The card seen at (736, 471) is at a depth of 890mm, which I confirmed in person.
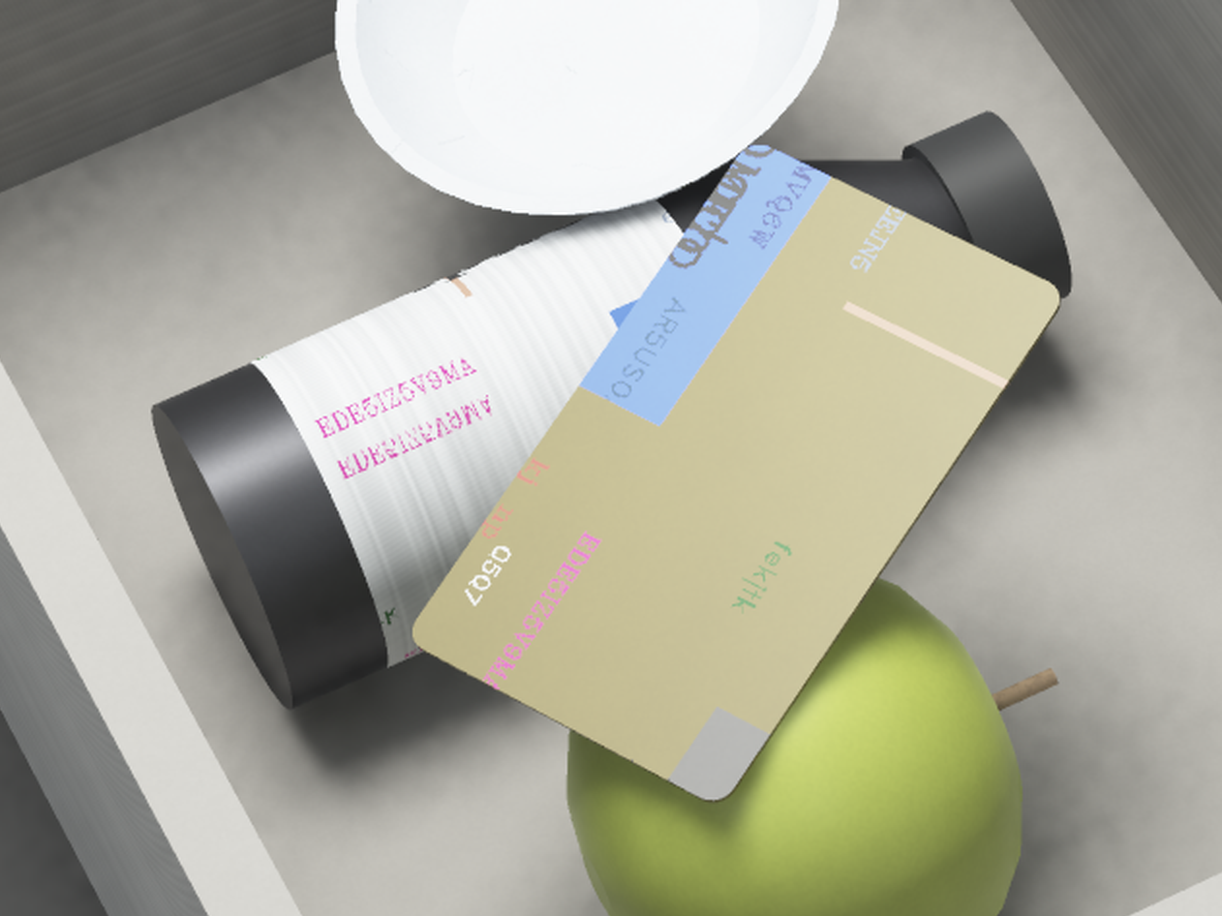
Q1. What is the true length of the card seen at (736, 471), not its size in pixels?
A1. 86mm

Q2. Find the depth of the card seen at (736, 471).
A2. 890mm

